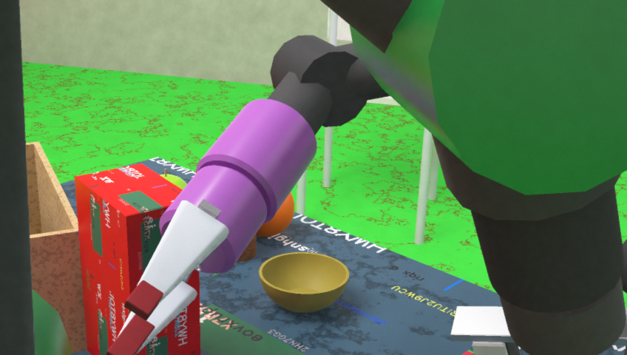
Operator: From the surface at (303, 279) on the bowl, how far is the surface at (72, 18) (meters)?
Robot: 3.908 m.
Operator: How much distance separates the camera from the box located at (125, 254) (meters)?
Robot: 0.639 m.
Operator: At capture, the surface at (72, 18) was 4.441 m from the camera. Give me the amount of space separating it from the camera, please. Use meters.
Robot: 4.441 m.
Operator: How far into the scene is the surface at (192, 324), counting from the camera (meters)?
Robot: 0.695 m.
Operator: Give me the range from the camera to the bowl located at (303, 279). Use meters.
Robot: 0.88 m.
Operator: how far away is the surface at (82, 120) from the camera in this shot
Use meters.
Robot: 3.611 m.
